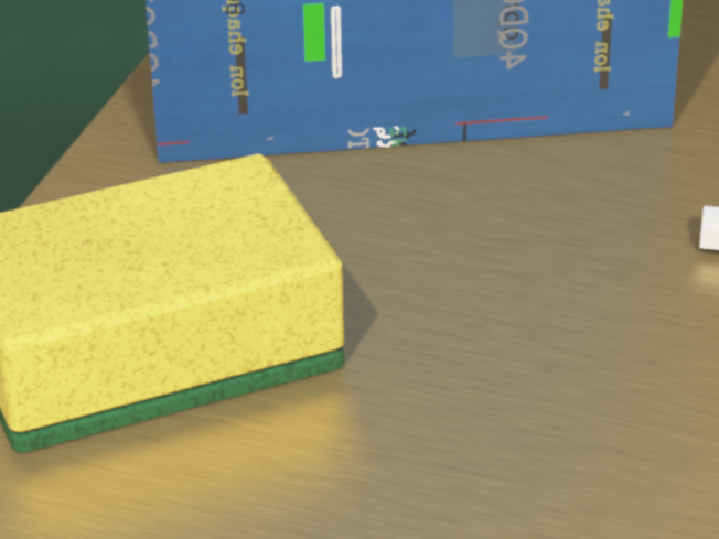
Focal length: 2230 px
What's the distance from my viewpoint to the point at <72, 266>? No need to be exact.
0.57 meters
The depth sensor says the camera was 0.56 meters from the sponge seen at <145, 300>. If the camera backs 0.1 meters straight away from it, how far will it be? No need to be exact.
0.66 meters
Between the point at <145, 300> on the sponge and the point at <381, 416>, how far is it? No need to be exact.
0.07 meters
